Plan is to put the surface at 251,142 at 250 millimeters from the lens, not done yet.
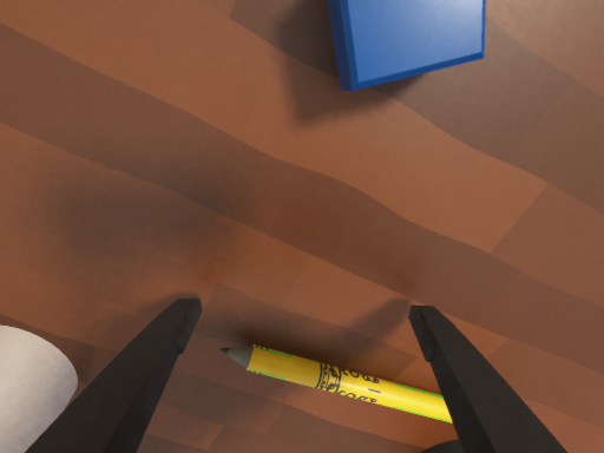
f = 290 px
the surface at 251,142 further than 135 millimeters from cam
No.

